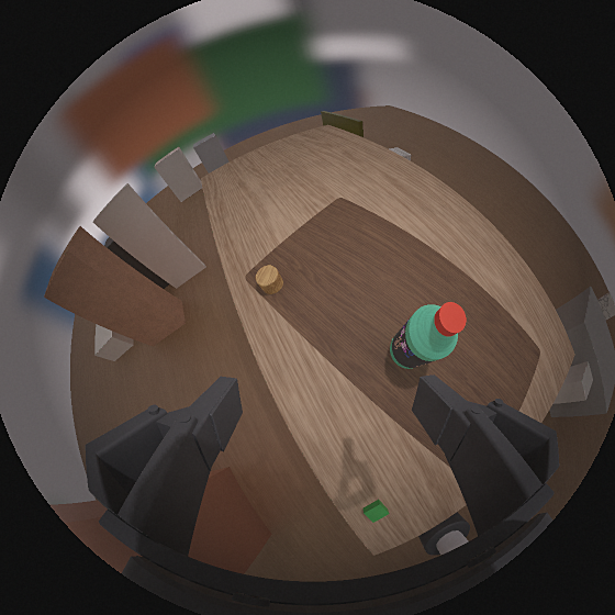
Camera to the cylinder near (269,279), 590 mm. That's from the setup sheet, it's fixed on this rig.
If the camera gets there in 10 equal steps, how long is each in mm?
That comes to 59 mm.
